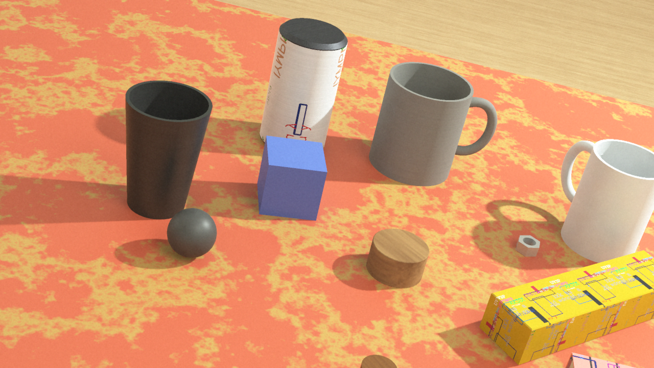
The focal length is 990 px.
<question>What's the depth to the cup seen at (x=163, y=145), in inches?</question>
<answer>Estimated at 31.2 inches.</answer>
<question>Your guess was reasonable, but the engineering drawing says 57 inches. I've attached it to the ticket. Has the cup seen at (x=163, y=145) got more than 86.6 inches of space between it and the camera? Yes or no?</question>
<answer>No</answer>
